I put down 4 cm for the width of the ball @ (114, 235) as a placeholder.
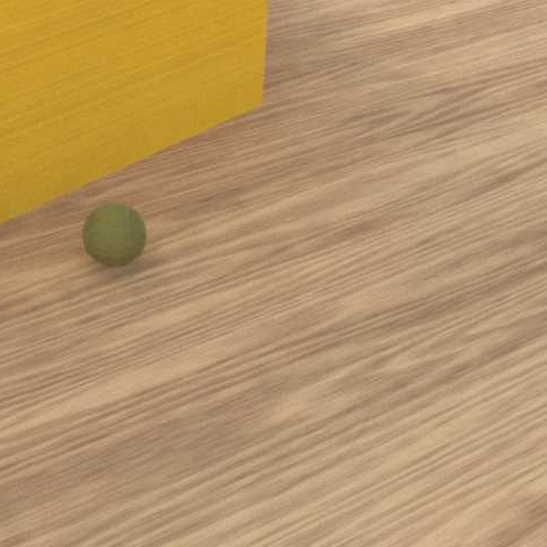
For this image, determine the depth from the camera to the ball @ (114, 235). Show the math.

True size ≈ 3.9 cm
Edges: (82, 234), (146, 234)
Size in pixels = 146 − 82 = 64 px
Focal length ≈ 1060 px
Distance from the camera = focal length × true size / size in pixels = 1060 × 3.9 / 64 = 64.6 cm
